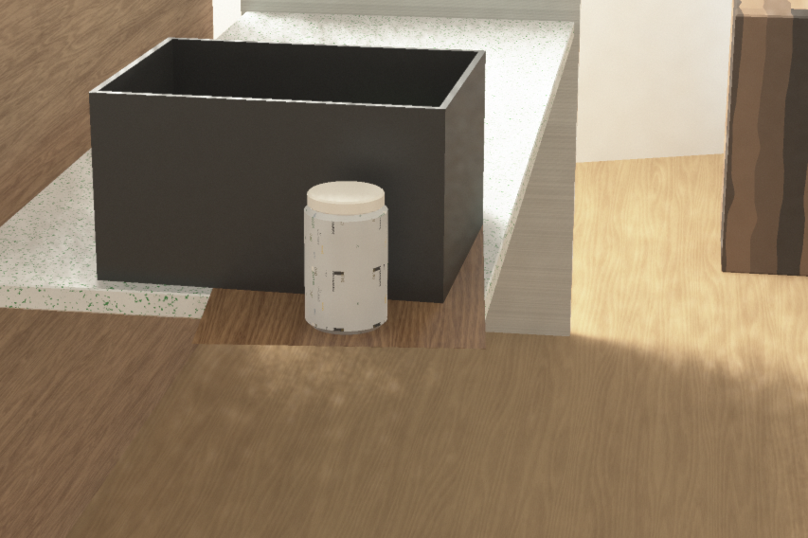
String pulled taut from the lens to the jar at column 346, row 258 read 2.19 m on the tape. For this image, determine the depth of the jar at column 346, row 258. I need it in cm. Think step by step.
Depth ≈ 219.0 cm, as given
Answer: 219.0 cm
